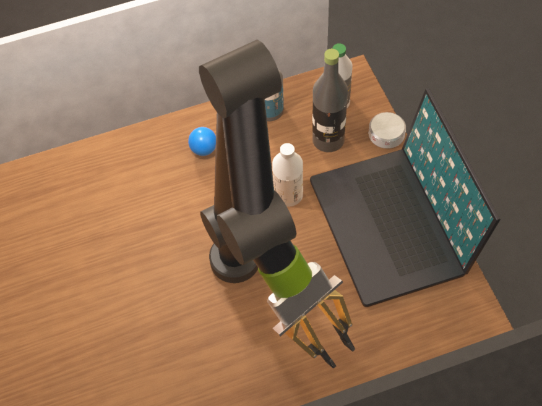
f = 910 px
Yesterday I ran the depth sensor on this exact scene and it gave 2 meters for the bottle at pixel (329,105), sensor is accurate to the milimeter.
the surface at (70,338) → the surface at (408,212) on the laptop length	0.79 meters
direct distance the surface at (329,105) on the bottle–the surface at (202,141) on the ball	0.31 meters
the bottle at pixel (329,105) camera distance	2 meters
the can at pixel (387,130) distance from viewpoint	2.14 meters
